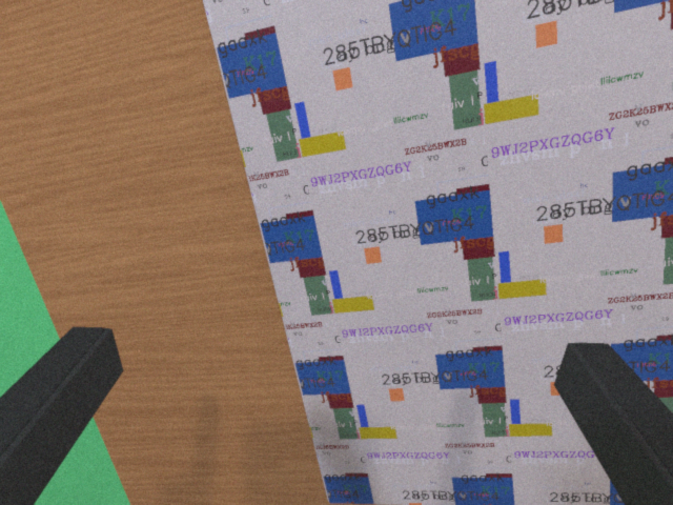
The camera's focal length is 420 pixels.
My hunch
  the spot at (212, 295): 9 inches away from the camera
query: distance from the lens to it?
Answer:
7 inches
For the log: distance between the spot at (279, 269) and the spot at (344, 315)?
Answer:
1 inch
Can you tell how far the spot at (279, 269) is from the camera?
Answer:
6 inches
